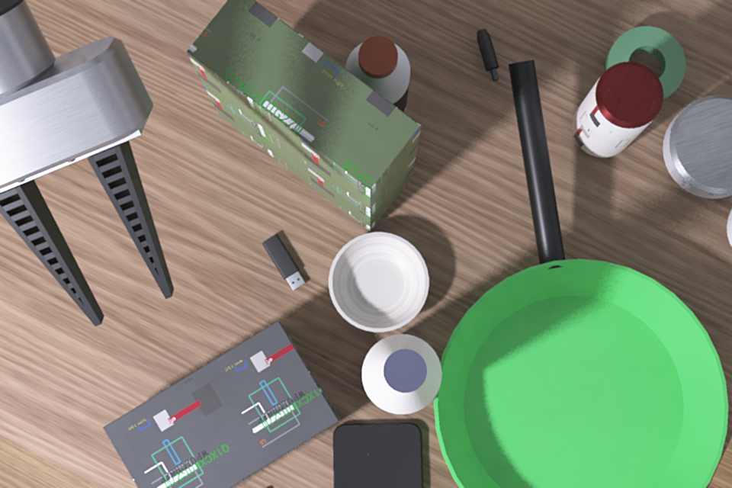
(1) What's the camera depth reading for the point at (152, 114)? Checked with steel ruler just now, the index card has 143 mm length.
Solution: 1208 mm.
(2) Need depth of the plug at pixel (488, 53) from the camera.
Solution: 1201 mm.
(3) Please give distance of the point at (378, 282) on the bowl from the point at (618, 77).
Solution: 269 mm.
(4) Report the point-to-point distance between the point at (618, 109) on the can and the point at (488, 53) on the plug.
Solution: 169 mm.
